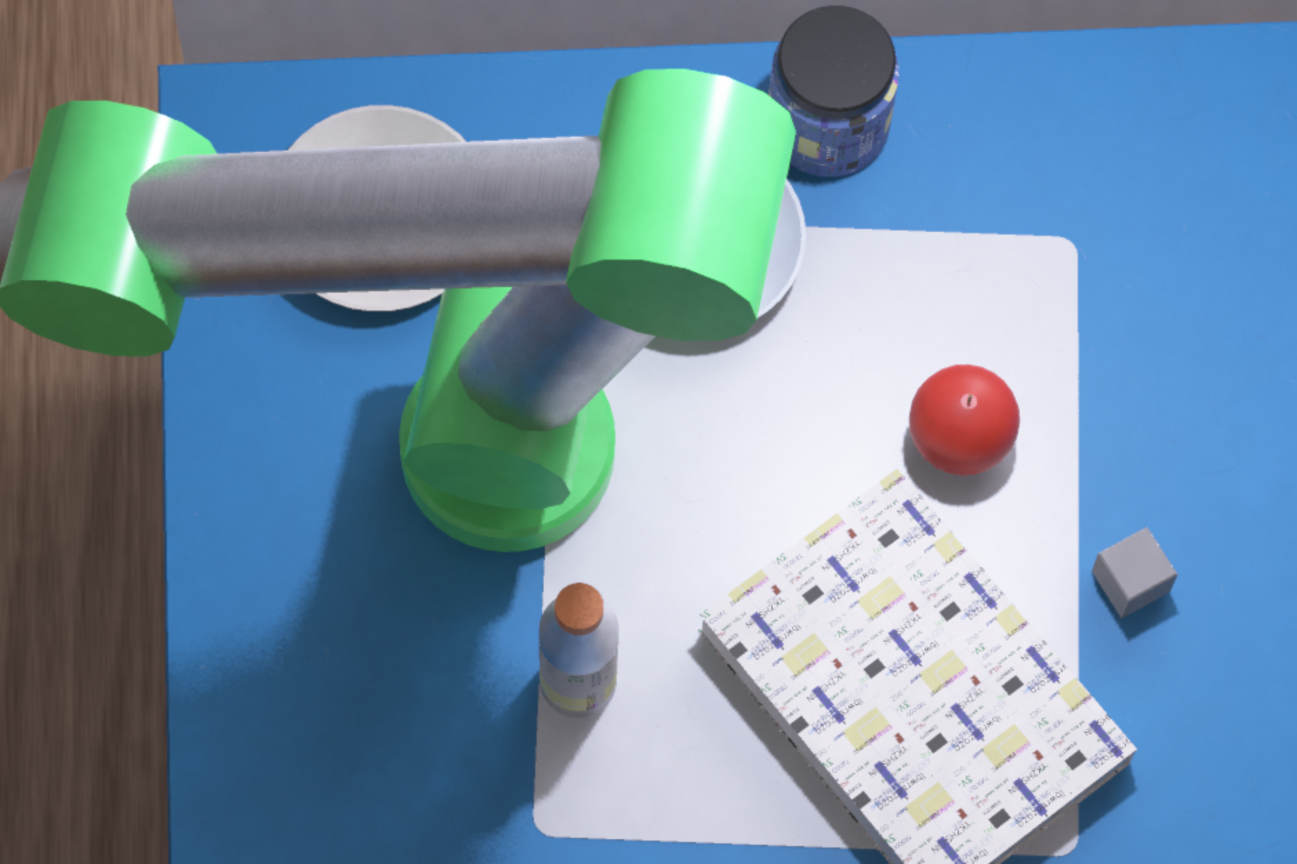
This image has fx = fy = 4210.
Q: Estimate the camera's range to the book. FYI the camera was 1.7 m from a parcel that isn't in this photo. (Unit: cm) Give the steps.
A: True span ≈ 16.9 cm
Endpoints: (814, 771), (1014, 607)
Span in pixels = √((1014 − 814)² + (771 − 607)²) = 259 px
Depth = focal length × true span ÷ span in pixels = 4210 × 16.9 ÷ 259 = 274.7 cm
